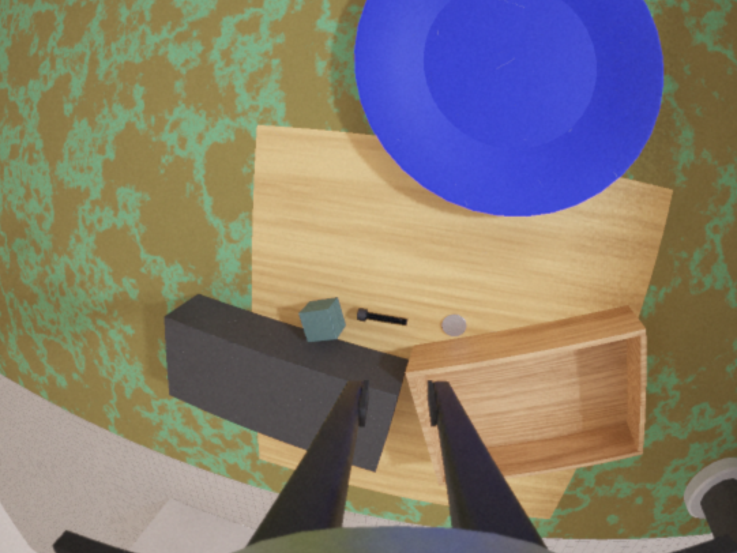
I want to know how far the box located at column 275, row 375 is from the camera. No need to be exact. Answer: 15 inches
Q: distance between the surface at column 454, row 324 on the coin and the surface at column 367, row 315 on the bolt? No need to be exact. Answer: 3 inches
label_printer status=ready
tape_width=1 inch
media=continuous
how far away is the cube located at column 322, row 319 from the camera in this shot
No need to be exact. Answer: 15 inches
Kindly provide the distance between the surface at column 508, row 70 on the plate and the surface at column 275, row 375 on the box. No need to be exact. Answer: 13 inches
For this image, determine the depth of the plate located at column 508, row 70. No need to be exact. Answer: 12 inches
